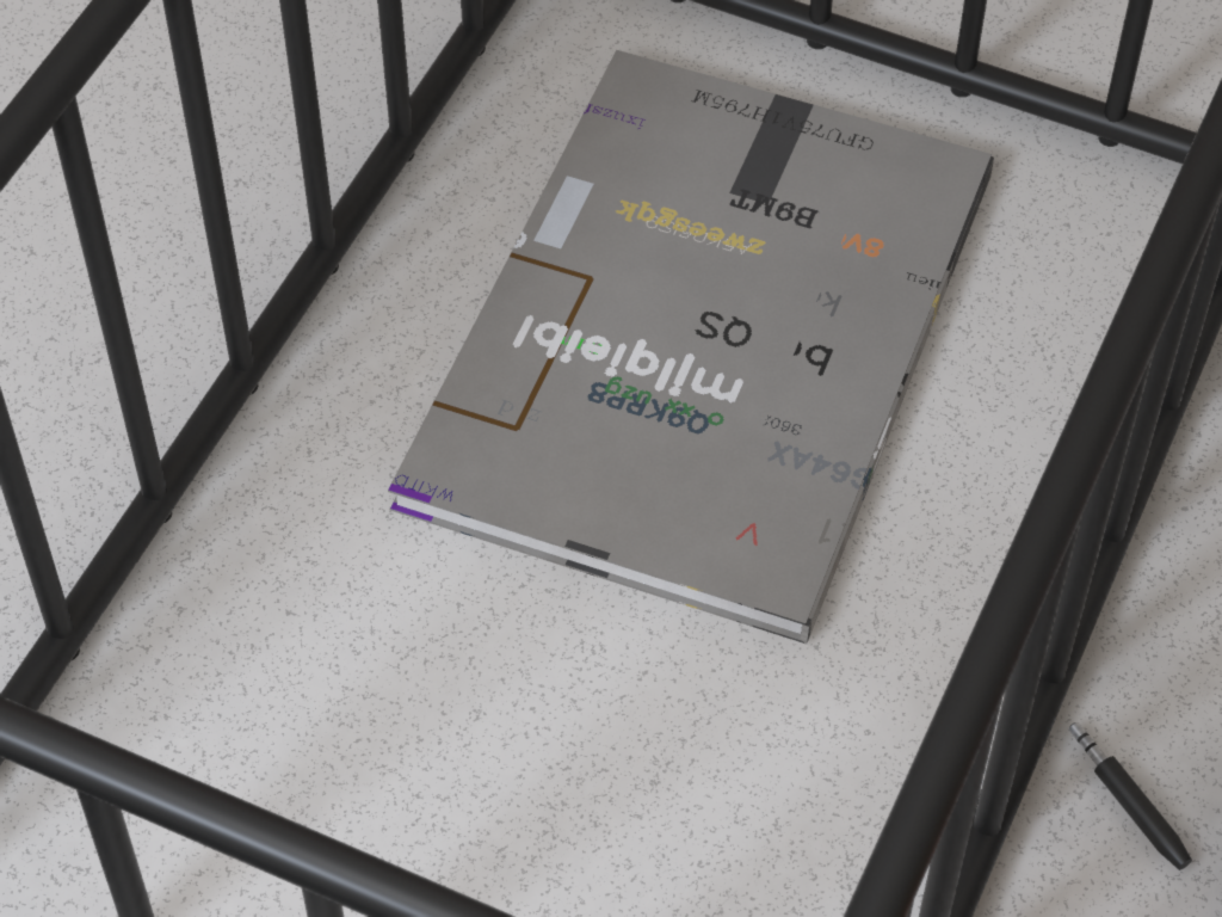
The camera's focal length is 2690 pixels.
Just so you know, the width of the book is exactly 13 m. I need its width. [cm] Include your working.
13 m can't be right, so I'll go by the picture.
Distance from the camera ~ 79.0 cm
Edges: (507, 260), (896, 413)
Size in pixels = sqrt((896 - 507)**2 + (413 - 260)**2) = 418 px
Physical size = distance from the camera * size in pixels / focal length = 79.0 * 418 / 2690 = 12.3 cm
